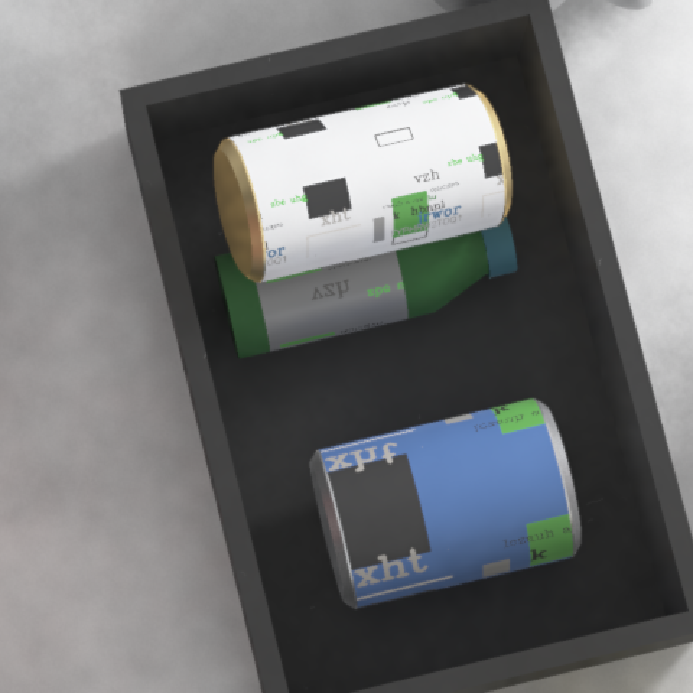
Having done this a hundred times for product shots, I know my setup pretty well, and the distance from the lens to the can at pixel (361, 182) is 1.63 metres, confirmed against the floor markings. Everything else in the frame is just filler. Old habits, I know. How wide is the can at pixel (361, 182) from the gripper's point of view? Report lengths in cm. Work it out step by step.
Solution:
Distance = 163.0 cm (as stated)
Opposite edges: (347, 112), (379, 252)
Apparent size = sqrt((379 - 347)**2 + (252 - 112)**2) = 144 px
Focal length ~ 3250 px
Physical size = distance * apparent size / focal length = 163.0 * 144 / 3250 = 7.2 cm
